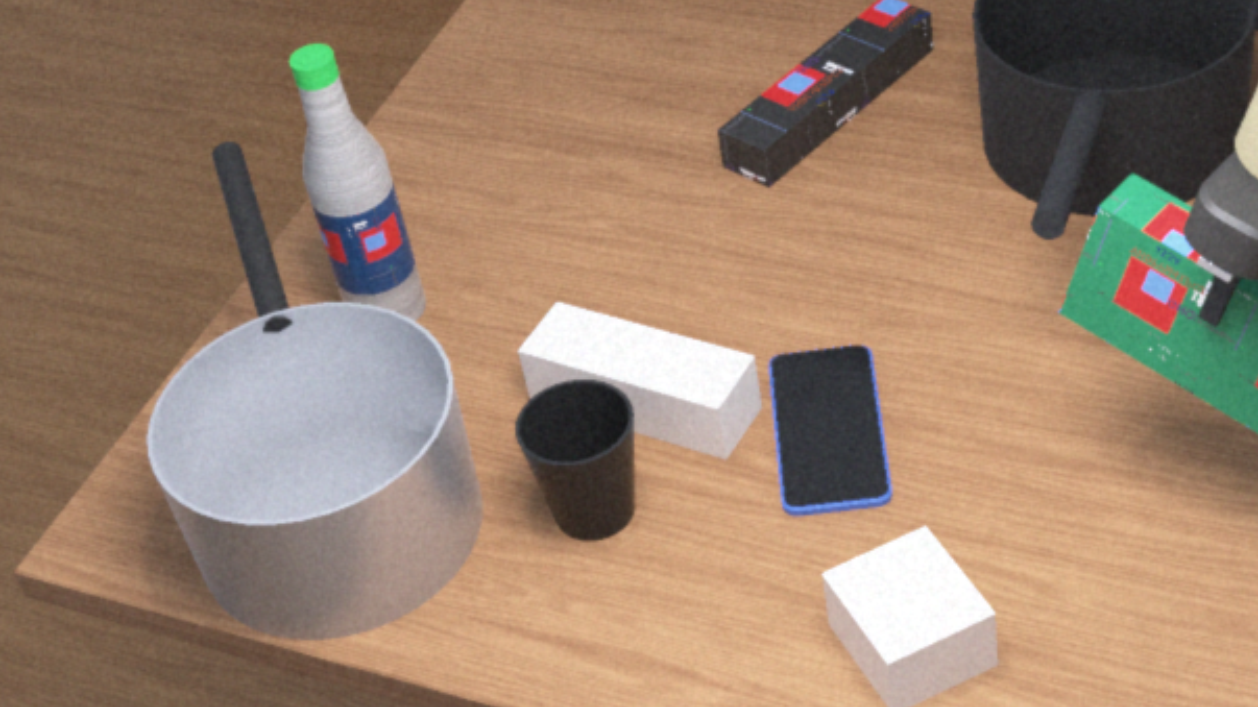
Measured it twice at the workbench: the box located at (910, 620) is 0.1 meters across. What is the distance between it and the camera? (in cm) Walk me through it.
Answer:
Physical span ≈ 10.0 cm (from the question)
Endpoints: (847, 649), (975, 588)
Span in the image = √((975 − 847)² + (649 − 588)²) = 142 px
Focal length ≈ 2220 px
Depth = focal length × physical span ÷ span in the image = 2220 × 10.0 ÷ 142 = 156.3 cm
